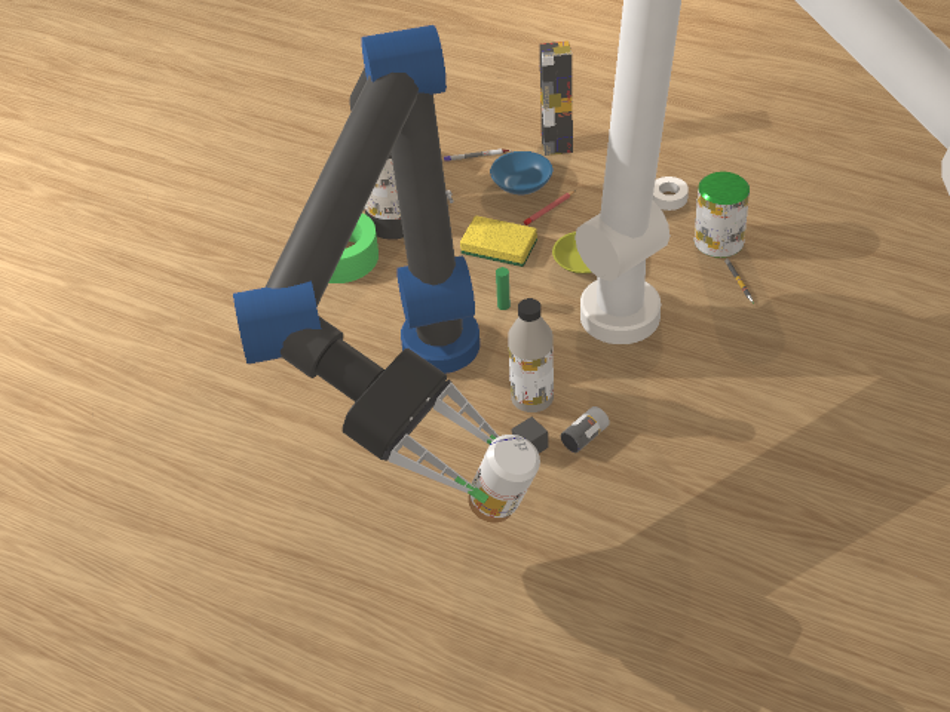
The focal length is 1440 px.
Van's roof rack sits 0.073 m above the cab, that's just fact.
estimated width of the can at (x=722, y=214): 0.07 m.
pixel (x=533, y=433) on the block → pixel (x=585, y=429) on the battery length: 0.07 m.
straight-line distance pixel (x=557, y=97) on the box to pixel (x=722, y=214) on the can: 0.35 m.
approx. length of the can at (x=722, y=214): 0.12 m.
